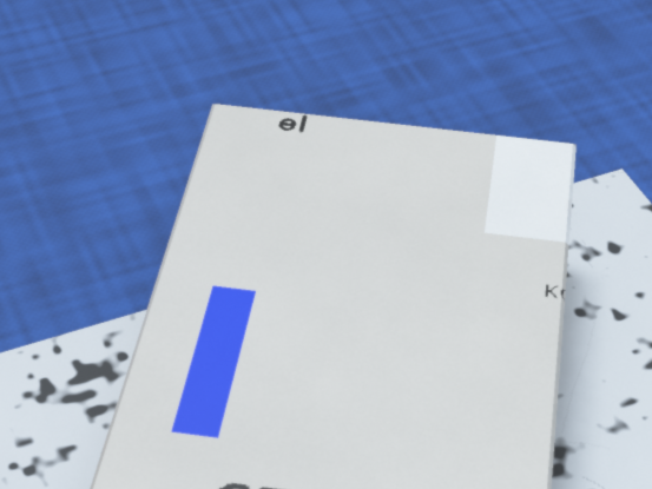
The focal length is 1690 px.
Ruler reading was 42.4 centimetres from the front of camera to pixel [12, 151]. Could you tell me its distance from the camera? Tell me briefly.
The distance from the camera to pixel [12, 151] is 42.4 centimetres.
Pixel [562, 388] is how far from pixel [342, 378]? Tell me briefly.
The distance from pixel [342, 378] to pixel [562, 388] is 7 centimetres.
